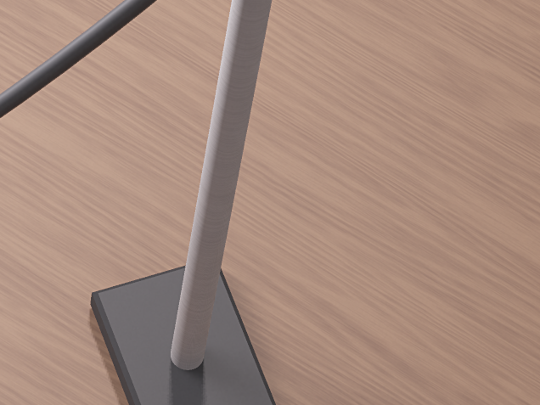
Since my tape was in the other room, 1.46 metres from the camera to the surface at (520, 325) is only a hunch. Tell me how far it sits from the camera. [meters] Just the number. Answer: 1.71
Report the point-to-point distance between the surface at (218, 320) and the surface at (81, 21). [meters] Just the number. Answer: 0.16
